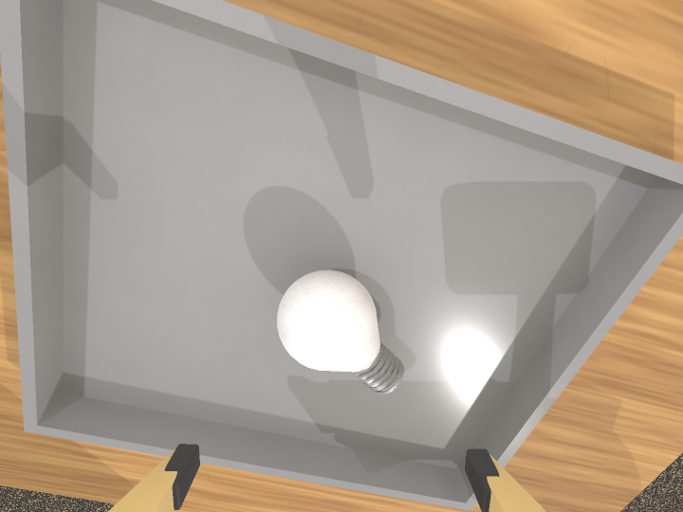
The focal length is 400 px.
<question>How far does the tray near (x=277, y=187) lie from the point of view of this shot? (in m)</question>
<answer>0.148 metres.</answer>
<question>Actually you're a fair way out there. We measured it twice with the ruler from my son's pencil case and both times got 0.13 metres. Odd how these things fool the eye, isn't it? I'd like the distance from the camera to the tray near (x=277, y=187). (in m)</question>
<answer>0.13 metres.</answer>
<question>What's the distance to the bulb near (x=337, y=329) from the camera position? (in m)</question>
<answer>0.118 metres.</answer>
